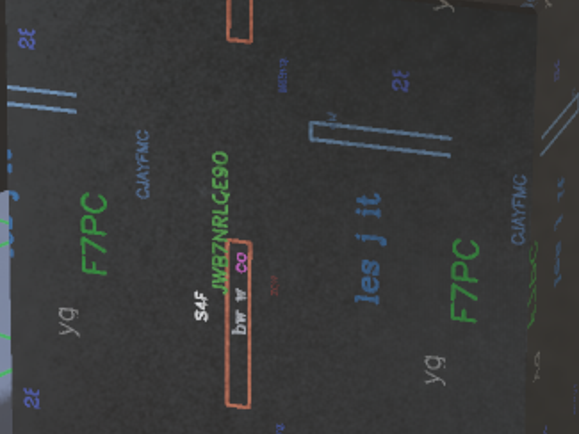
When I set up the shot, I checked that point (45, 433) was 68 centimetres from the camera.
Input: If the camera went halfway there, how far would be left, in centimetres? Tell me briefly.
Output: Going by the figure you gave, it's 34 centimetres.
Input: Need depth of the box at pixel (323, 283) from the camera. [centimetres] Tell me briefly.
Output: Depth: 66 centimetres.
